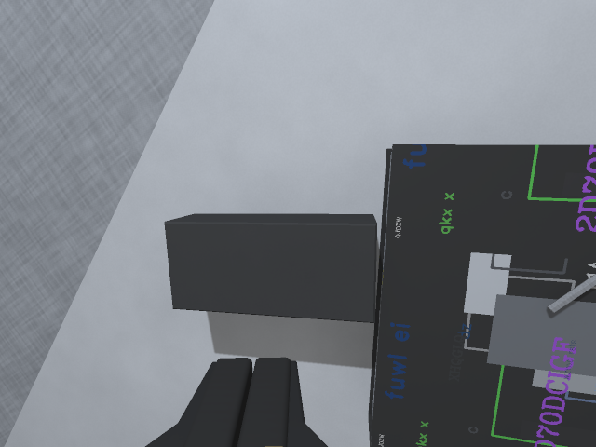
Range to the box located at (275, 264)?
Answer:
About 12.7 cm
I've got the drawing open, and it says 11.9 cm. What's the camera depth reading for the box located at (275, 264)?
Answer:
11.9 cm
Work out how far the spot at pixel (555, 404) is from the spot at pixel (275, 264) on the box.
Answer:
About 12 cm
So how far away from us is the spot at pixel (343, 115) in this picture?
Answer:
About 13 cm
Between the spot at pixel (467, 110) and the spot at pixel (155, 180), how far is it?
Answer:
About 14.8 cm
